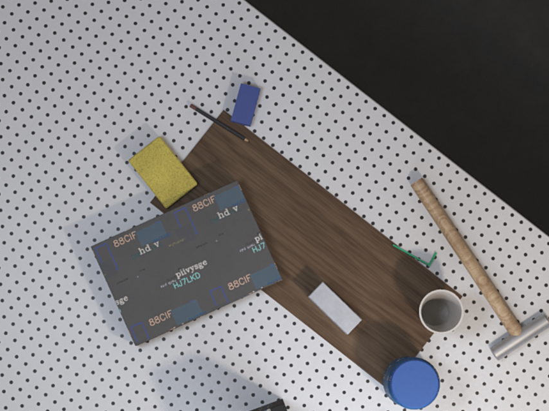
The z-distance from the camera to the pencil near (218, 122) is 3 metres.
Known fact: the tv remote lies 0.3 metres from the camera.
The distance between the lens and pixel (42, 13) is 3 metres.
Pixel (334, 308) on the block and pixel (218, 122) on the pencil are 0.4 metres apart.
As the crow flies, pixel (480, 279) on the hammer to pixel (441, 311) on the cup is 0.1 metres.
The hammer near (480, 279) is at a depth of 3 metres.
